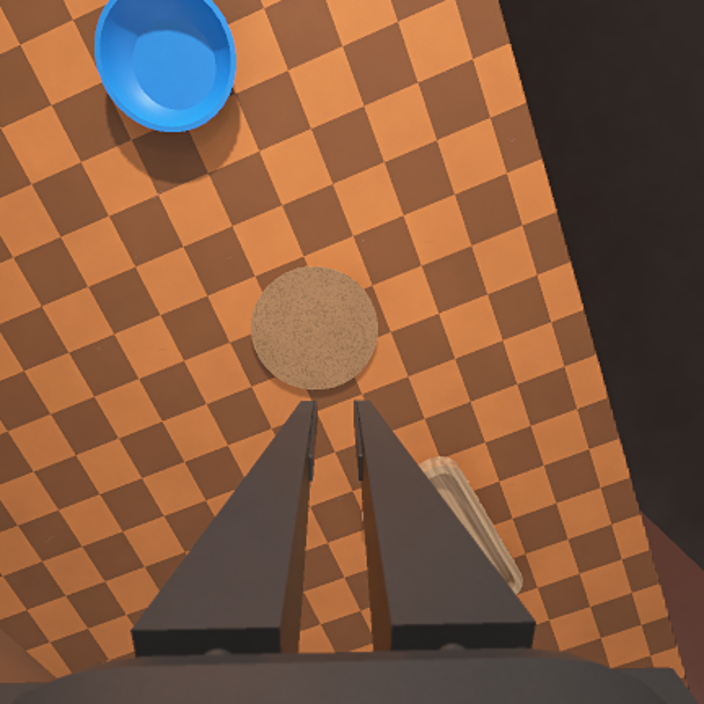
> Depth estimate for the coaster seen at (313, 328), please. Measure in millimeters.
It's about 277 mm away.
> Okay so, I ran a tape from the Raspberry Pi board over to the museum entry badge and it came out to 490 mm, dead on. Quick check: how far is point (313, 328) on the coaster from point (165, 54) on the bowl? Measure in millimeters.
Just about 187 mm.
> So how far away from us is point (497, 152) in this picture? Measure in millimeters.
Depth: 249 mm.
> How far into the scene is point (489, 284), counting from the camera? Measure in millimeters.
Roughly 276 mm from the viewpoint.
